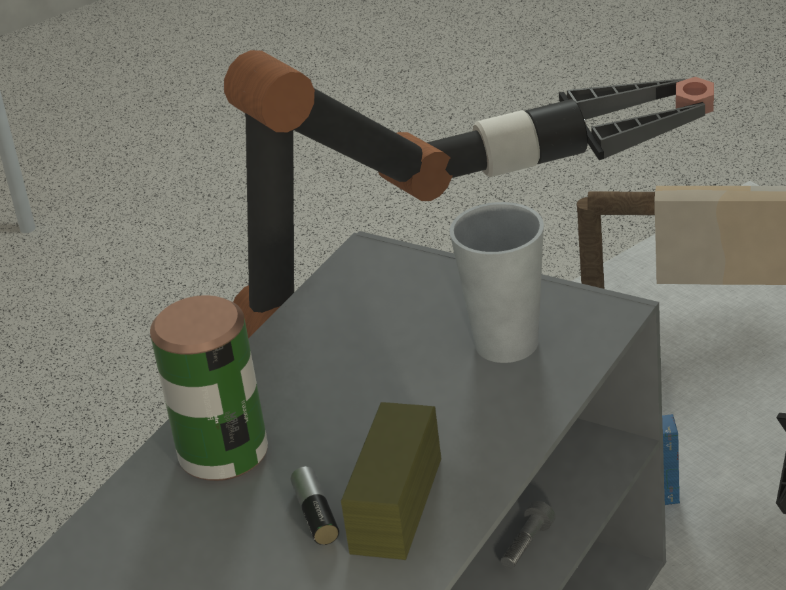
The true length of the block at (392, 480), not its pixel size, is 0.4 feet.
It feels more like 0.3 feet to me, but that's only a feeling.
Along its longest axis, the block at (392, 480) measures 0.4 feet.
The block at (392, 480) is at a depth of 4 feet.
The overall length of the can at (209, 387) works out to 0.4 feet.
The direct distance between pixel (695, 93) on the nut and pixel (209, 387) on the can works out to 2.7 feet.
